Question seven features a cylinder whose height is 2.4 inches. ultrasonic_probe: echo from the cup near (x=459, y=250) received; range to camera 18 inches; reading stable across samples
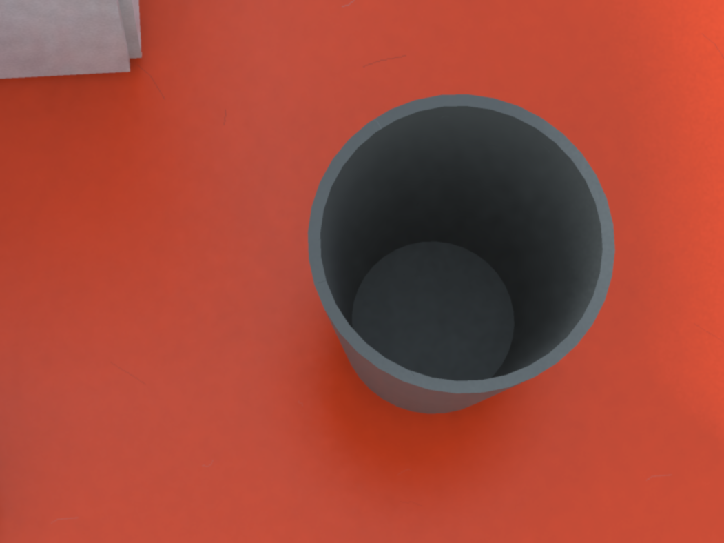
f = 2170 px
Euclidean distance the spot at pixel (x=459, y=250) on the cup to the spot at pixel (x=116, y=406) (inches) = 3.1
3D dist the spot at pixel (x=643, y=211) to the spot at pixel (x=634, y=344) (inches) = 1.2
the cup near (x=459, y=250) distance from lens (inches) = 18
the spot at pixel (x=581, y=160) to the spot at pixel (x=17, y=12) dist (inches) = 4.6
